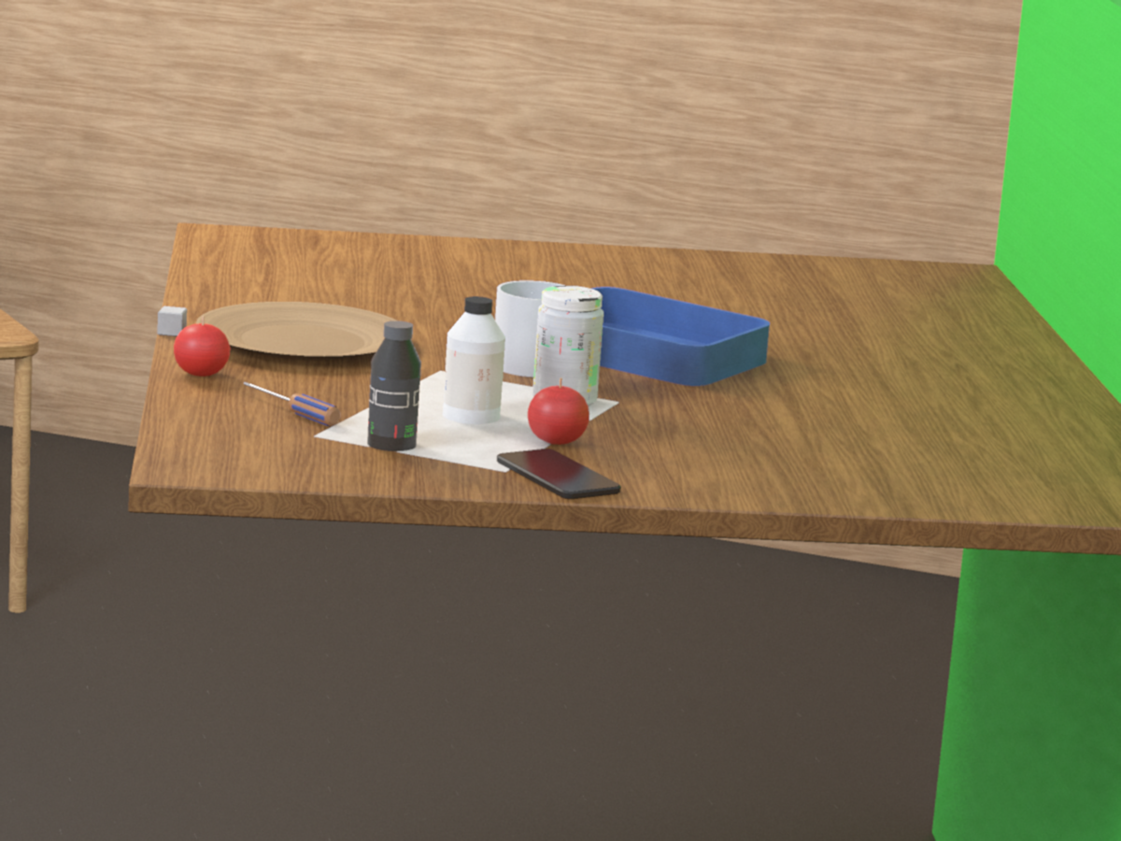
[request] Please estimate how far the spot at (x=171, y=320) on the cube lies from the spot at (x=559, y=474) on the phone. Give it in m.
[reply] 0.66 meters
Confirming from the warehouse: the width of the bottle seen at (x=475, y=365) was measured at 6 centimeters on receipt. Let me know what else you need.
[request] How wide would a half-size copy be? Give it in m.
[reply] 0.03 meters
